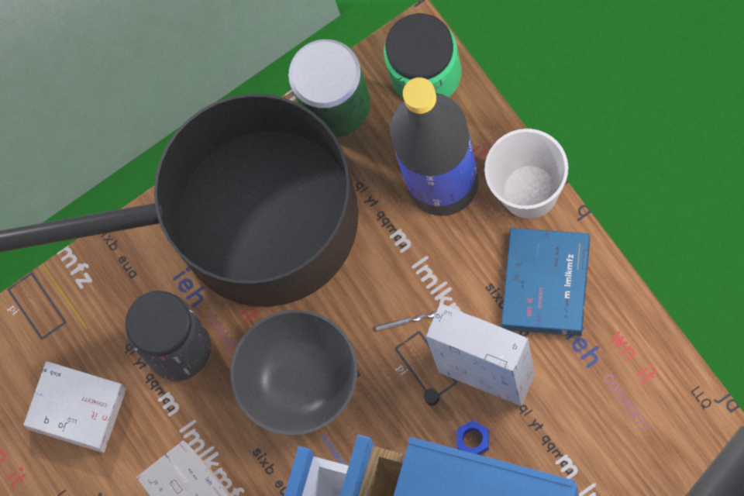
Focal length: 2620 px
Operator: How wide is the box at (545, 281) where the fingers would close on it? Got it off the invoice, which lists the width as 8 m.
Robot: 8 m can't be right. It looks like about 8 cm.
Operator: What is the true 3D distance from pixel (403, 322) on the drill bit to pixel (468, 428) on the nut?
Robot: 13 cm.
